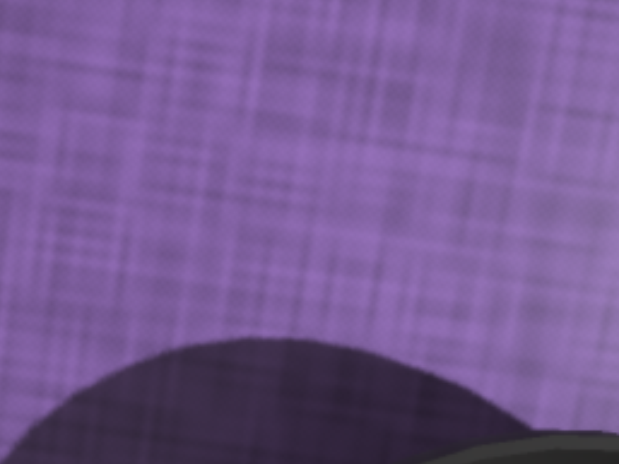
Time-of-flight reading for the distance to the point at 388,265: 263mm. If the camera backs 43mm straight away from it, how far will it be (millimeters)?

306mm

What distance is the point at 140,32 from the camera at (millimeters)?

Approx. 251mm

